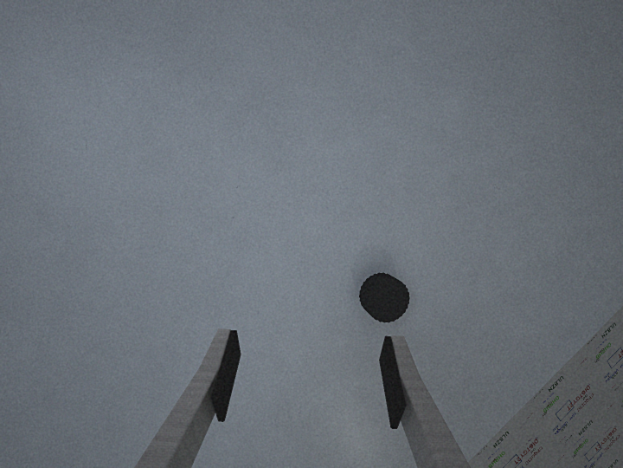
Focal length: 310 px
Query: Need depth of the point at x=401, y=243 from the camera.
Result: Looks like 0.258 m.
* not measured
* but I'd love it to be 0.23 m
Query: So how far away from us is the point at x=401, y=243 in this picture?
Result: The depth is 0.258 m.
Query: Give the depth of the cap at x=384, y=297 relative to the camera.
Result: It's about 0.242 m away.
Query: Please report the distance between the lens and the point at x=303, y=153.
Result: Depth: 0.227 m.
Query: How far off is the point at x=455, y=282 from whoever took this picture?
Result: I'd say 0.277 m.
